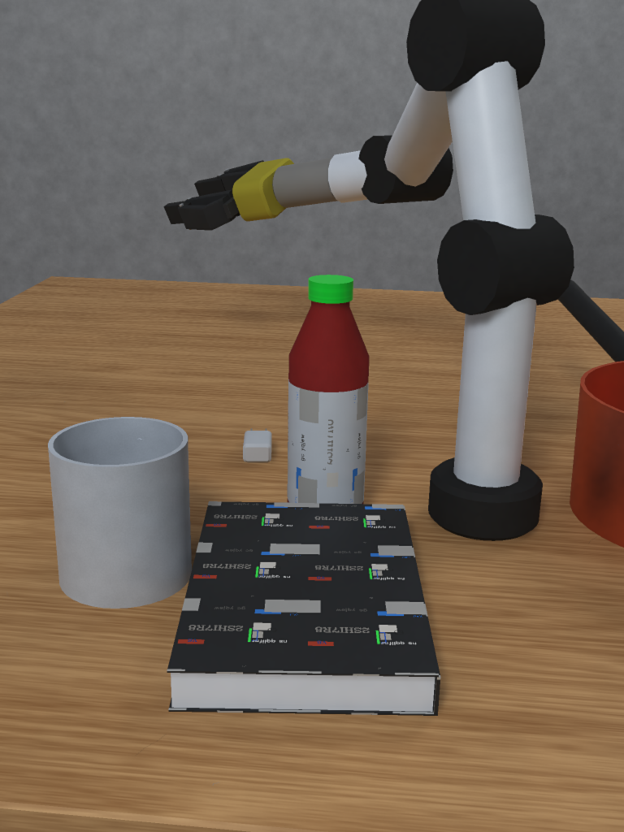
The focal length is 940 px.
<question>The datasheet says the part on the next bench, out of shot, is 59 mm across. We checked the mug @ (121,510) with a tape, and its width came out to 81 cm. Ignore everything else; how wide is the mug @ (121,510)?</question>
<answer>81 cm can't be right. It looks like about 81 mm.</answer>
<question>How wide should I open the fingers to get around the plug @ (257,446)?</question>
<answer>23 mm</answer>
